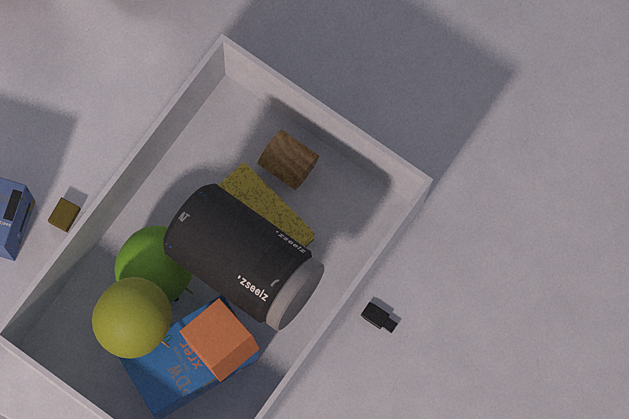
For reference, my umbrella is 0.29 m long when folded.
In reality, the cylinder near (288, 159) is 0.05 m wide.
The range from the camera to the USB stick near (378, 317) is 1.79 m.
